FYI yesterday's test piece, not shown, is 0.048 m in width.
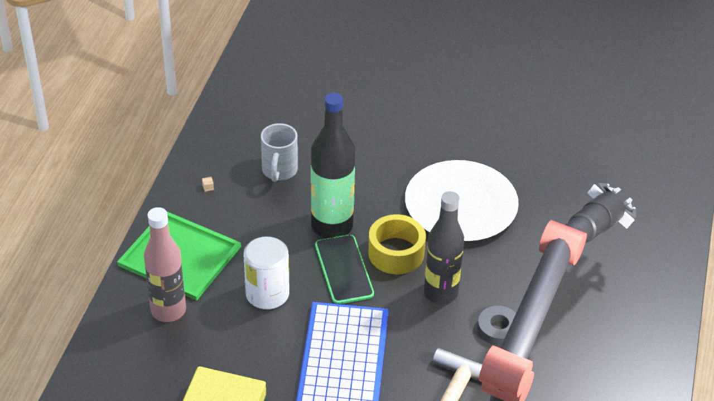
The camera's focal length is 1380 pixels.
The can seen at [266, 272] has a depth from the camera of 2.29 m.
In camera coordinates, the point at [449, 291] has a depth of 2.36 m.
